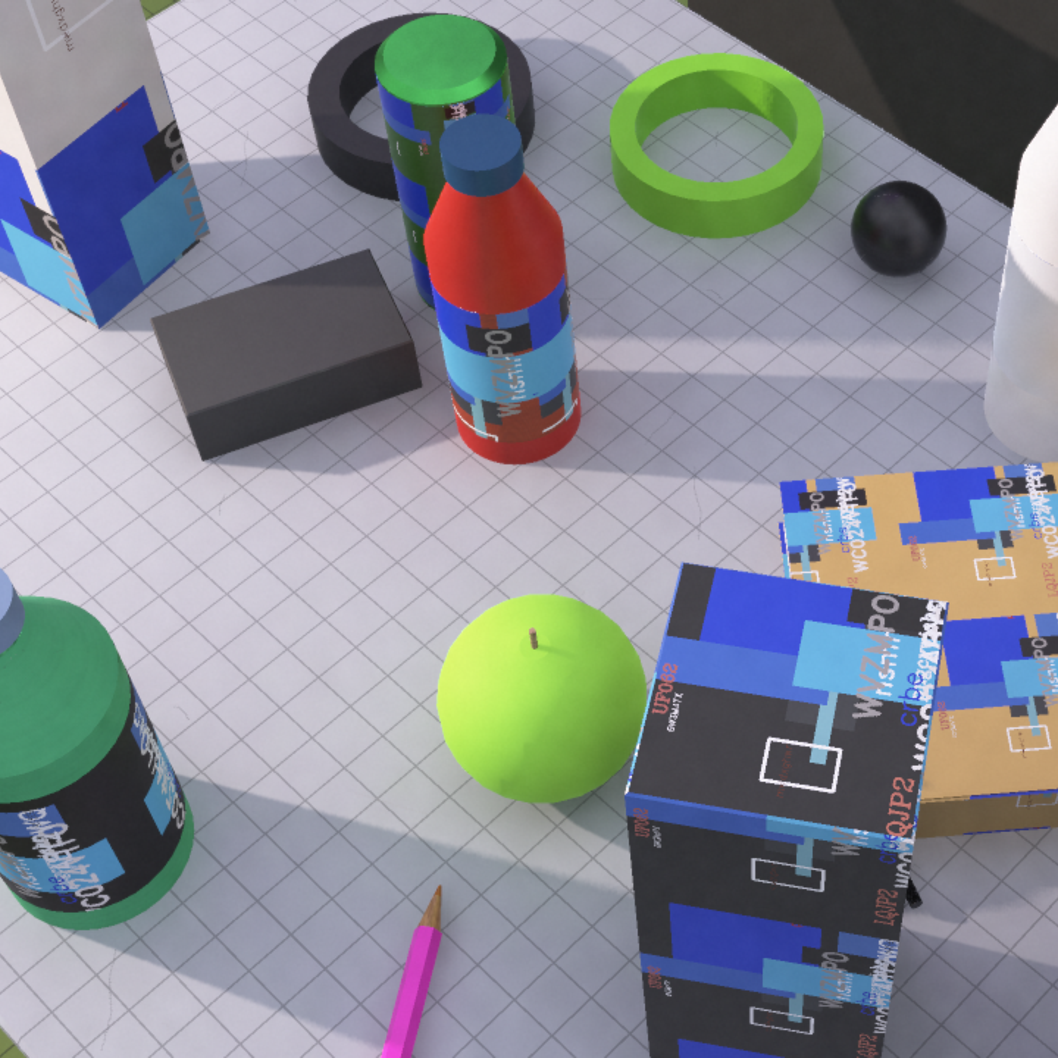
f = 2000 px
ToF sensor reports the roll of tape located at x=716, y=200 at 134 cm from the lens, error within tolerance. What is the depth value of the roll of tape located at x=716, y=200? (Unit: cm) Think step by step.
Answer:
Distance = 134.0 cm (your figure)
There's nothing to calculate: the depth is 134.0 cm.
